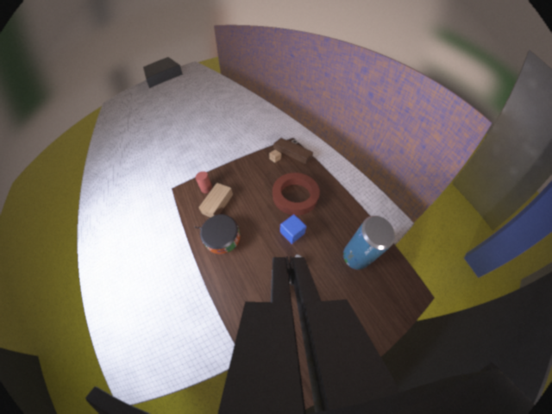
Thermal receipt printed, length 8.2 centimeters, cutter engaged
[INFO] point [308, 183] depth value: 50 centimeters
